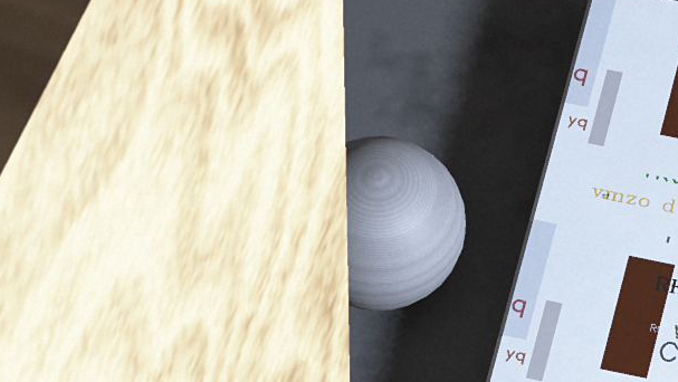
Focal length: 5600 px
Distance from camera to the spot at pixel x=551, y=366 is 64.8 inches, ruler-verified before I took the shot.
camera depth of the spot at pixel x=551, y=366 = 64.8 inches
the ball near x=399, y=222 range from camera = 65 inches
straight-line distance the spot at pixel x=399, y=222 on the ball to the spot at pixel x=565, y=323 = 2.3 inches
